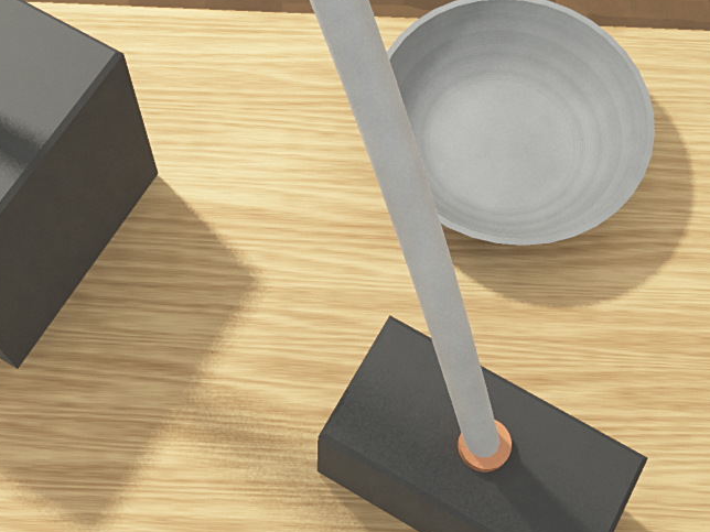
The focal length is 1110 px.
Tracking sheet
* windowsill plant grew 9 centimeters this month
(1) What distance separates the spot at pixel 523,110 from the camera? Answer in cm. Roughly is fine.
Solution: Approximately 53 centimeters.
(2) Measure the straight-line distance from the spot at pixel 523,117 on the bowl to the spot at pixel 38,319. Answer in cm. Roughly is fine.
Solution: They're about 24 centimeters apart.
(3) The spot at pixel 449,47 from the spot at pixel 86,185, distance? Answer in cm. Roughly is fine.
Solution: Estimated: 19 centimeters.
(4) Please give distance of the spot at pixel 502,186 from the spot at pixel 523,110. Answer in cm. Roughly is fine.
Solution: Around 4 centimeters, point to point.
